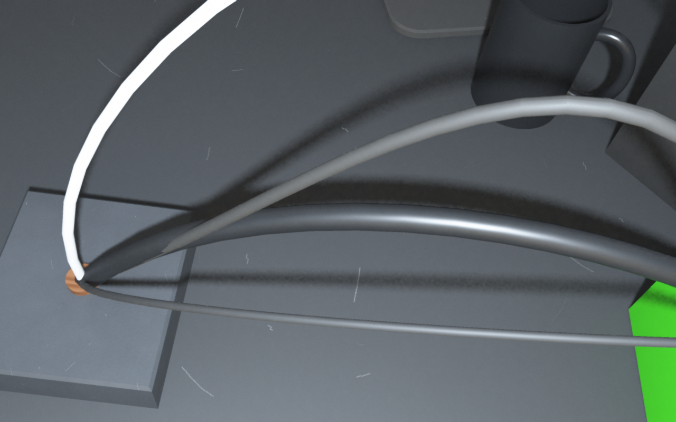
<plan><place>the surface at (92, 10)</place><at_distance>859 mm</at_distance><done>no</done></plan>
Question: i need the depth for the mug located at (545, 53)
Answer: It's 502 mm away.

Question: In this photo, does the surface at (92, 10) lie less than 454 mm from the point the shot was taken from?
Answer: No.

